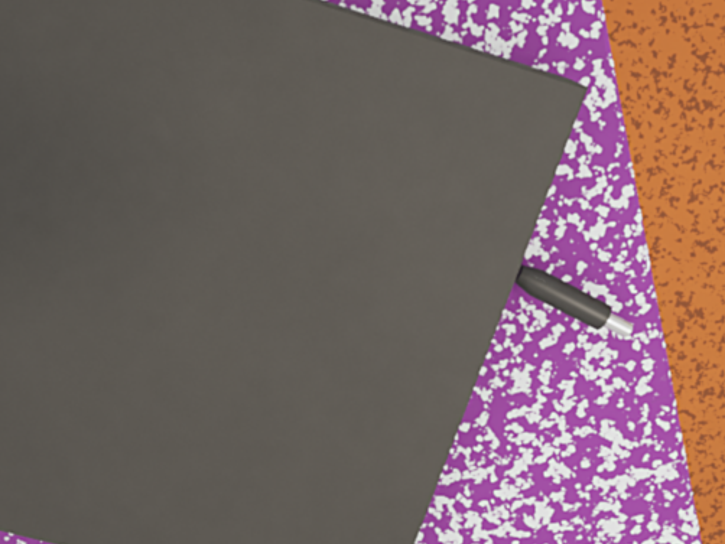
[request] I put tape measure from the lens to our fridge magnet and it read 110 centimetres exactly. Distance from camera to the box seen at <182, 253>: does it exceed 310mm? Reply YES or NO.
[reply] NO
